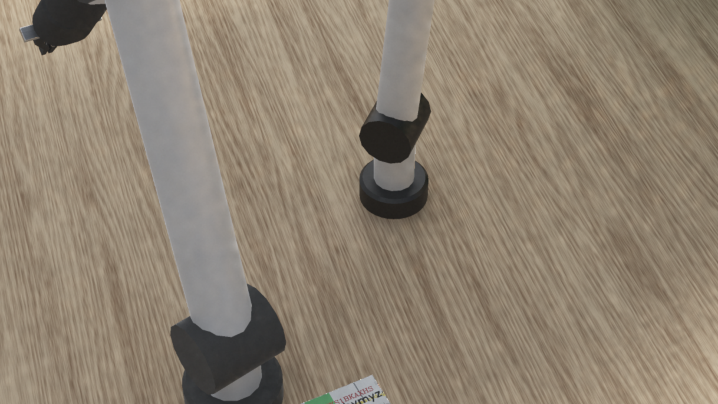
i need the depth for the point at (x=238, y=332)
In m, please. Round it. Around 1.4 m
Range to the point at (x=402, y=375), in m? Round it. Around 1.5 m
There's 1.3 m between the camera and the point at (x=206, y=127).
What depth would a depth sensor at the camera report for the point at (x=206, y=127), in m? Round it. 1.3 m
